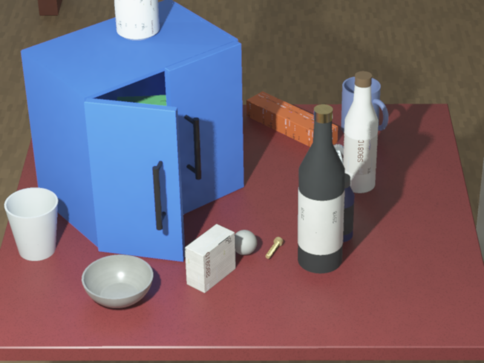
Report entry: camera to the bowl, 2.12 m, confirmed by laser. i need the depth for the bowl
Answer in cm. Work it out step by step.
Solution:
Depth ≈ 212.0 cm, as given
No estimate is needed, so the answer is 212.0 cm.
